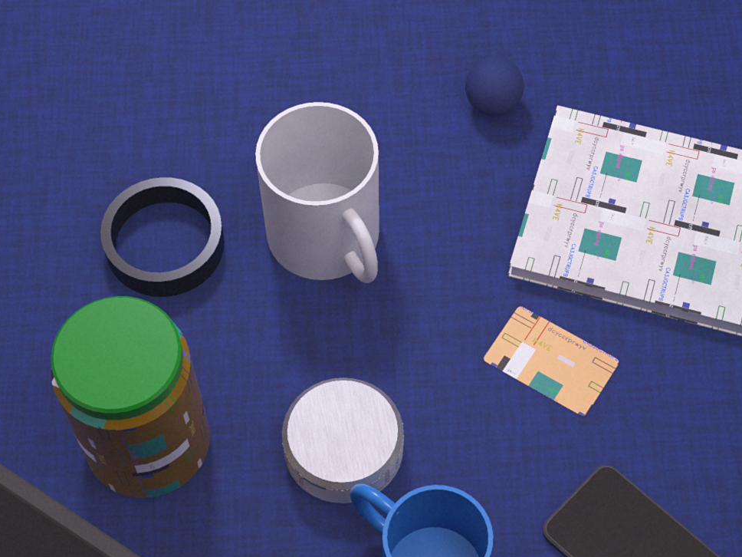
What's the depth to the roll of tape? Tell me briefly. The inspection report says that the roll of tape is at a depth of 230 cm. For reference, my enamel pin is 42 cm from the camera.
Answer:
Using the given value, 230 cm.
